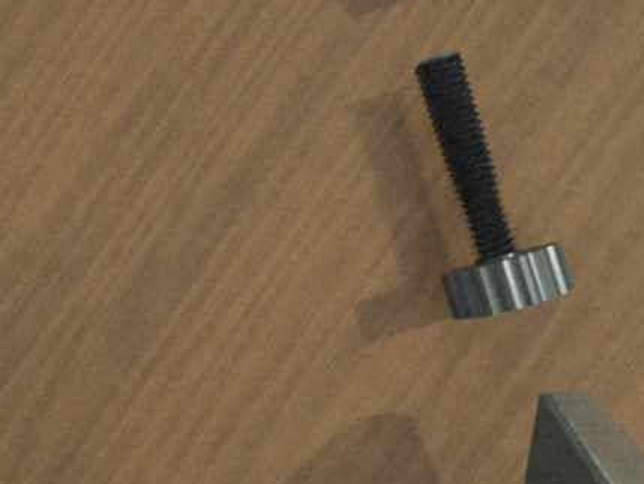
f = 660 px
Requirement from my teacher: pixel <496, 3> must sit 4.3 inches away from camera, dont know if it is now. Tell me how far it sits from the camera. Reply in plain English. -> Pixel <496, 3> has a depth from the camera of 5.8 inches.
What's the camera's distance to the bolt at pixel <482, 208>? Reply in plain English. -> In camera coordinates, the bolt at pixel <482, 208> has a depth of 5.1 inches.
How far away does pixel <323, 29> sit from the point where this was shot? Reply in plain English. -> In camera coordinates, pixel <323, 29> has a depth of 5.8 inches.
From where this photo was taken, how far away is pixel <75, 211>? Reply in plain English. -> Pixel <75, 211> has a depth from the camera of 5.9 inches.
